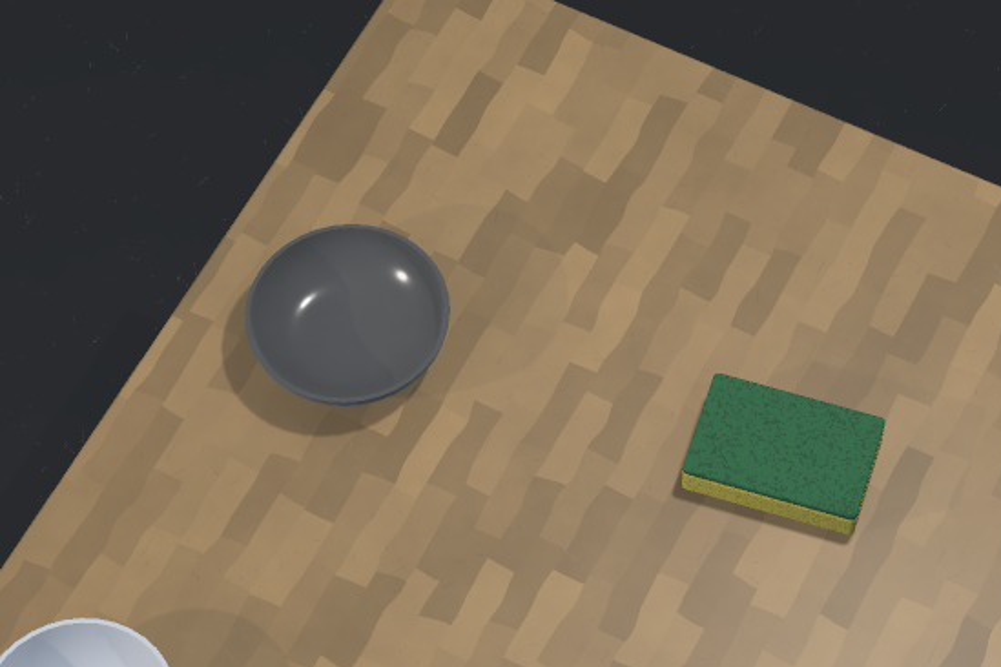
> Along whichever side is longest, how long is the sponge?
Roughly 11 centimetres
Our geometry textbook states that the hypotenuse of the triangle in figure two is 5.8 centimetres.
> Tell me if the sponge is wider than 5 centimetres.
Yes
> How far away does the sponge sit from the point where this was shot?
Roughly 173 centimetres
